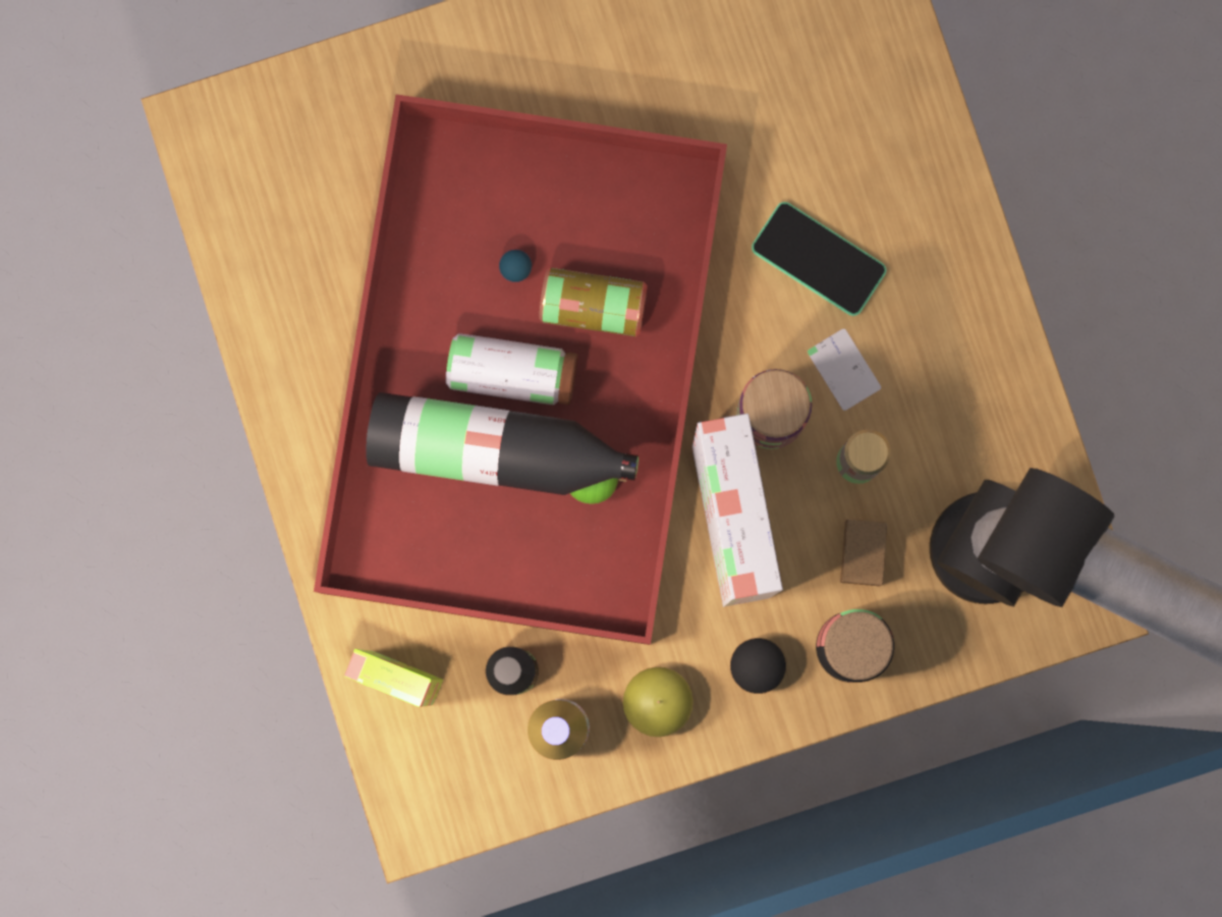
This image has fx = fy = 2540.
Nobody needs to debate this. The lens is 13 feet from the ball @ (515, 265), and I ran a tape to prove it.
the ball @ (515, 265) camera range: 13 feet.
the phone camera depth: 13 feet.
